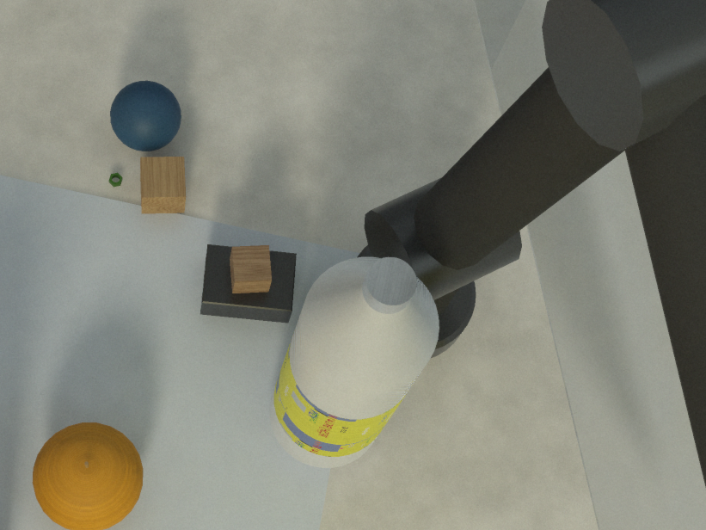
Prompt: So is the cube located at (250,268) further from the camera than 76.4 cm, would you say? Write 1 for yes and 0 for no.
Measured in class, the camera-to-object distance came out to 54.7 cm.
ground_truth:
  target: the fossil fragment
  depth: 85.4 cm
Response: 0

